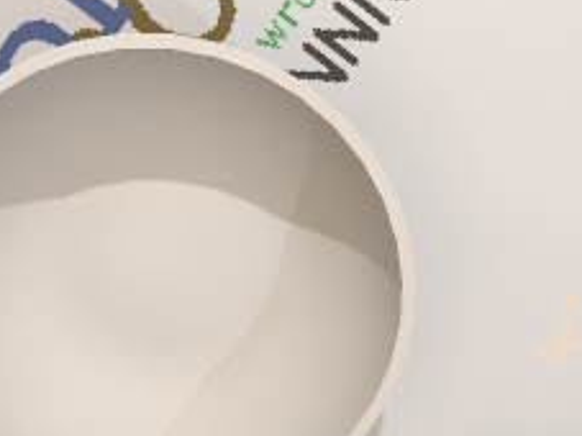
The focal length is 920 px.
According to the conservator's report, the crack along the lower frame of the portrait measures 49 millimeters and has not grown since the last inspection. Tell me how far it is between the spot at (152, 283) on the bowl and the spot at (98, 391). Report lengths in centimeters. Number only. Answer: 3.1
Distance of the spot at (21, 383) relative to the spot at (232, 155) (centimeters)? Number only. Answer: 7.6
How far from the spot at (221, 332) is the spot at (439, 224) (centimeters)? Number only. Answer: 6.2
